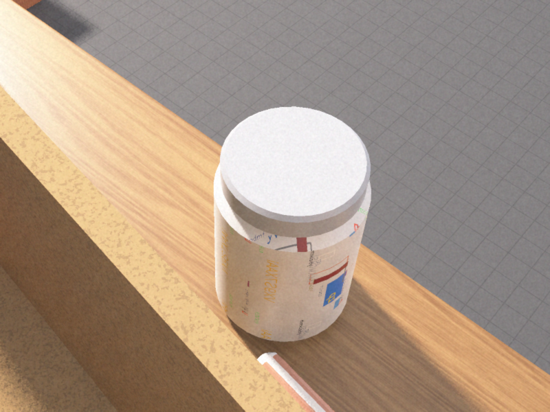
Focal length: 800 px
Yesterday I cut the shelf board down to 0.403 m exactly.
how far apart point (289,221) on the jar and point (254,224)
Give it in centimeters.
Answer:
They're about 1.8 cm apart.
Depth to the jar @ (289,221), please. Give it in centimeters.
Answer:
That's 33.6 cm.
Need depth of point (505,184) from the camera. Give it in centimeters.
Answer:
I'd say 133.6 cm.
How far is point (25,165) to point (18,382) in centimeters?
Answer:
Somewhere around 17.1 cm.
